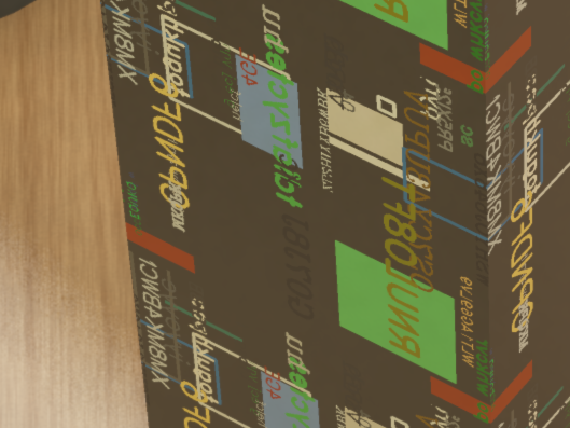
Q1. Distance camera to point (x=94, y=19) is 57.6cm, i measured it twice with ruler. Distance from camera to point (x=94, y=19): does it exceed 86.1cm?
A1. No.

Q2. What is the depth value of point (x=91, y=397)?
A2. Point (x=91, y=397) has a depth from the camera of 52.4cm.

